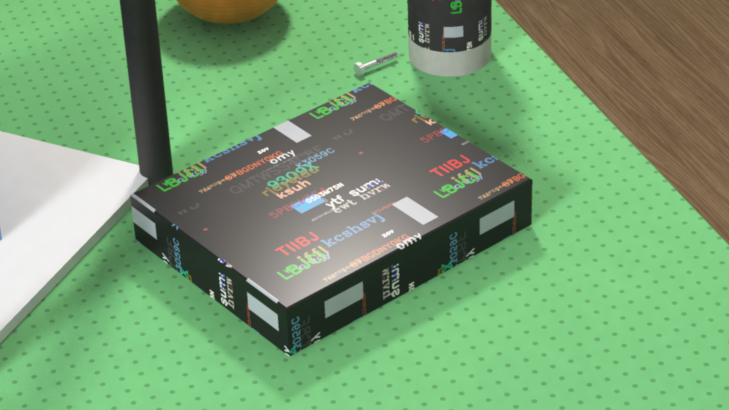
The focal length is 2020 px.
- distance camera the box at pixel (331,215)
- 93.1 cm
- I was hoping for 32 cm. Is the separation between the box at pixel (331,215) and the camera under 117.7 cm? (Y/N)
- Y
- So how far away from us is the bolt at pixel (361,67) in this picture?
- 107.9 cm
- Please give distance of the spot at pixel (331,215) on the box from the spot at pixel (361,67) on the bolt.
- 16.8 cm
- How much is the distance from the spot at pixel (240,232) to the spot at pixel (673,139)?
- 127.4 cm
